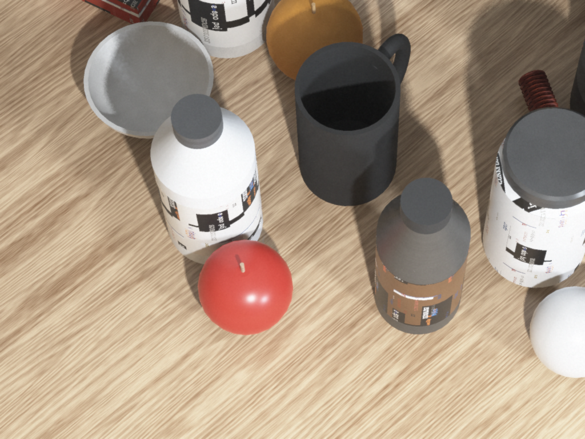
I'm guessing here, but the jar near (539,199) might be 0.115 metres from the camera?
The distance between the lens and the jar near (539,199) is 0.975 metres.
